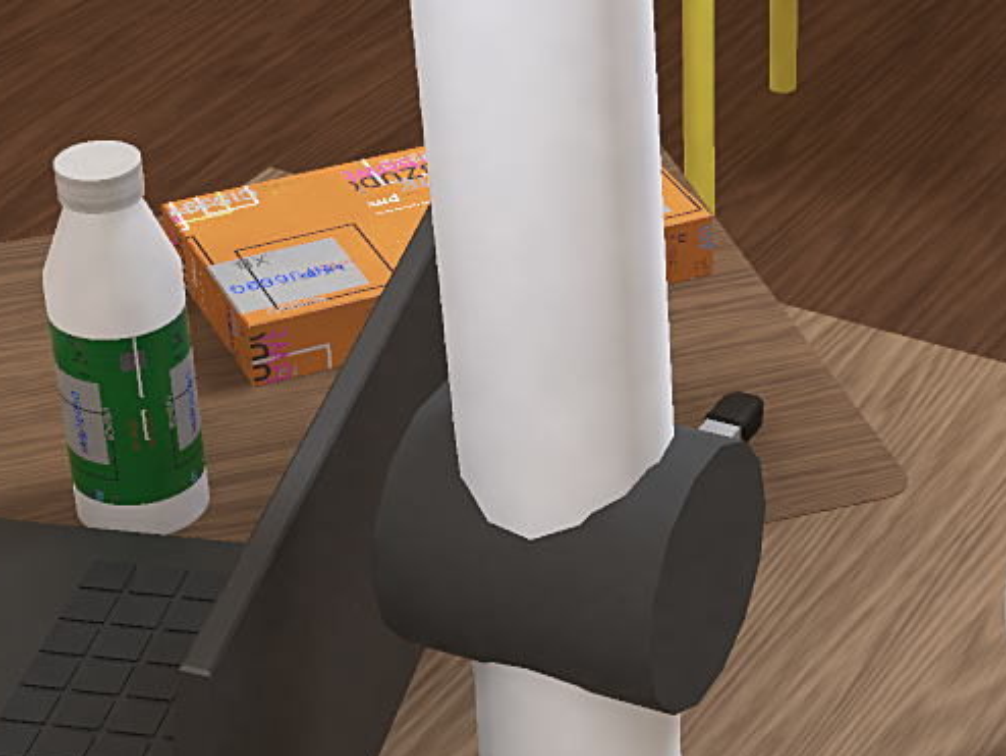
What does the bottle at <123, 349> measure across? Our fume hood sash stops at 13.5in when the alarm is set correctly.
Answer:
The bottle at <123, 349> has a width of 1.9in.
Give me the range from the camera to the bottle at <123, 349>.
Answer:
Seen from the camera, the bottle at <123, 349> lies at a depth of 41.3in.
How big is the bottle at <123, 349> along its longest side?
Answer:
The span of the bottle at <123, 349> along its longest direction is 5.8in.
